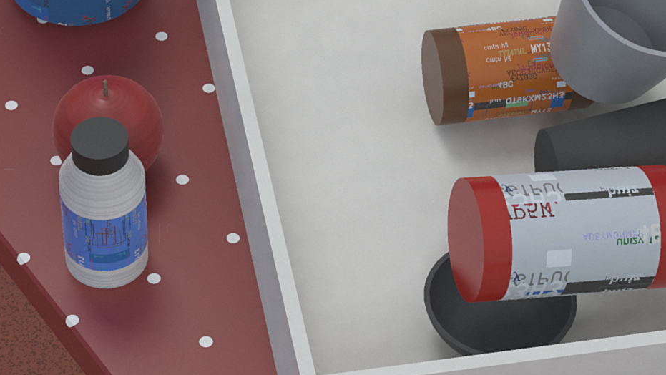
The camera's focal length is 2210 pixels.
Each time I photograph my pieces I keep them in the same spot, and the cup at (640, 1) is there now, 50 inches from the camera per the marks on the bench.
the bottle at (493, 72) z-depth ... 50 inches
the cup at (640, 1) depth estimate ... 50 inches
